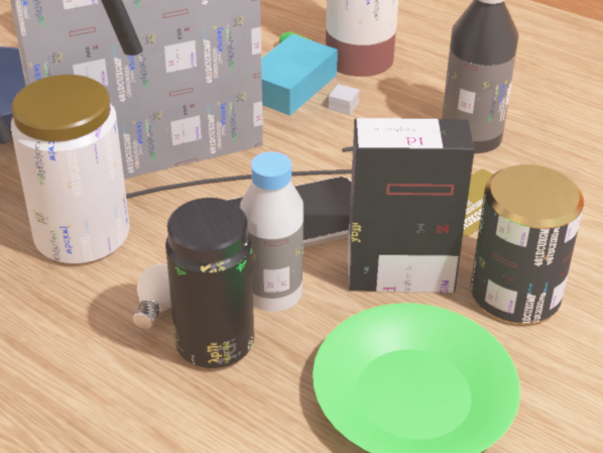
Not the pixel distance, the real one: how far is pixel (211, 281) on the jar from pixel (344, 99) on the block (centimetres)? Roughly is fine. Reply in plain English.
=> Just about 37cm.
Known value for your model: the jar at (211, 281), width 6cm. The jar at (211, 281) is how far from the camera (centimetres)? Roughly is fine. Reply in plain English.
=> The camera is 72cm from the jar at (211, 281).
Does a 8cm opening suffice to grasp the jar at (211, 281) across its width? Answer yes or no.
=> Yes.
